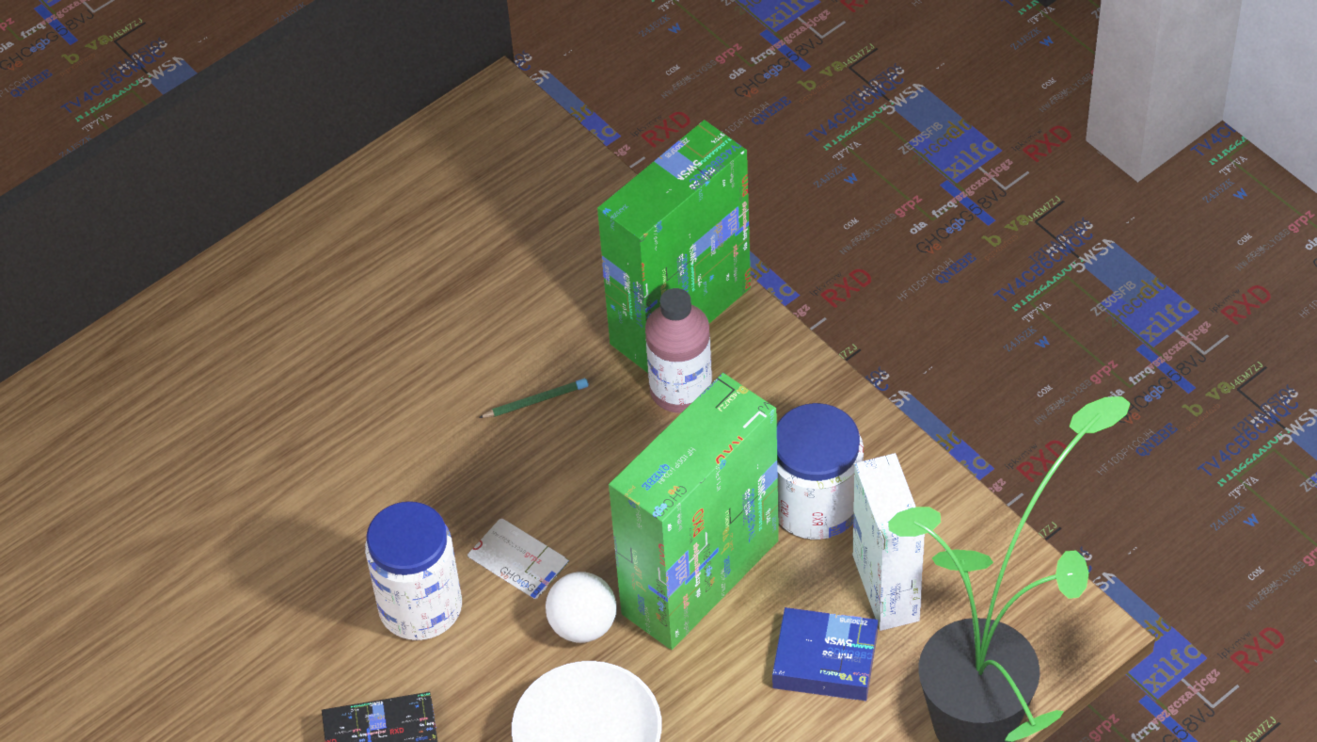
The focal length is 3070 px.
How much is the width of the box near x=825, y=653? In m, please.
0.09 m.
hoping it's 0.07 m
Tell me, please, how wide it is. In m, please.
0.09 m.
